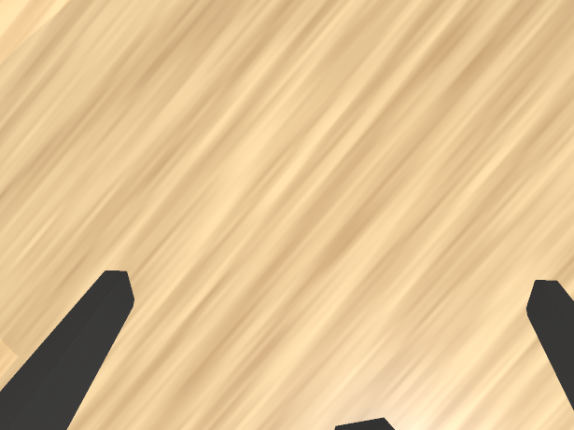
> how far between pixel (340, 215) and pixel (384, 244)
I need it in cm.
1.6 cm
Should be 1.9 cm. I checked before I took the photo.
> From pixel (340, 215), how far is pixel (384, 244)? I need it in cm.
1.9 cm
